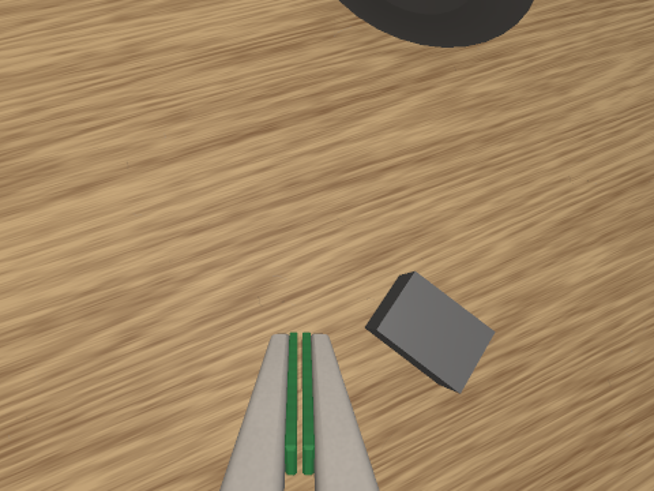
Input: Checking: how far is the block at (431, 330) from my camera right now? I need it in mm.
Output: 186 mm
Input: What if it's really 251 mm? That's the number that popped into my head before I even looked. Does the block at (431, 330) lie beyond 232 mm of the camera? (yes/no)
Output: No
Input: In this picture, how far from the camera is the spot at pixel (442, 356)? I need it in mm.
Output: 184 mm
